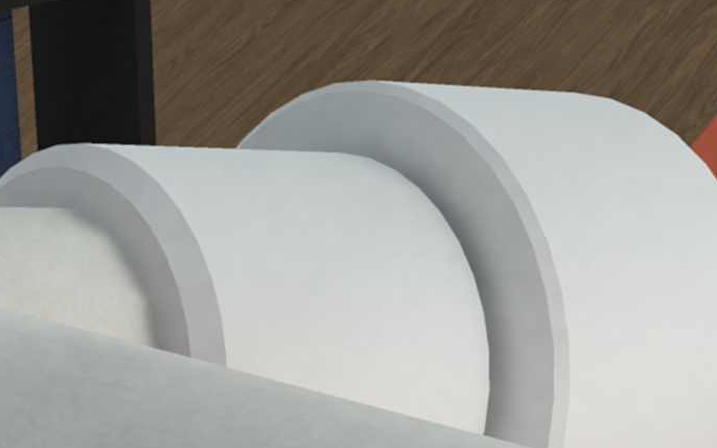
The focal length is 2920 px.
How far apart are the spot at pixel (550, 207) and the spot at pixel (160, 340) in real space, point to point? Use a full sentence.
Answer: From the spot at pixel (550, 207) to the spot at pixel (160, 340) it is 0.061m.
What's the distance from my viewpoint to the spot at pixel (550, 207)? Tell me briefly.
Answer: The spot at pixel (550, 207) is at a depth of 0.388m.
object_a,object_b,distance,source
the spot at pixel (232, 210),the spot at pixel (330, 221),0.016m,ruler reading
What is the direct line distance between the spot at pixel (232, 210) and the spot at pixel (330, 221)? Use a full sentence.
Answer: The direct distance between the spot at pixel (232, 210) and the spot at pixel (330, 221) works out to 0.016m.
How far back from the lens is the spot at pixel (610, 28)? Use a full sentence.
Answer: In camera coordinates, the spot at pixel (610, 28) has a depth of 2.84m.
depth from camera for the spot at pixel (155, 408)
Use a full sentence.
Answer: The distance from the camera to the spot at pixel (155, 408) is 0.254m.
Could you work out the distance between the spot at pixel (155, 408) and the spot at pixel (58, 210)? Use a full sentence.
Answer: The 3D distance between the spot at pixel (155, 408) and the spot at pixel (58, 210) comes to 0.113m.
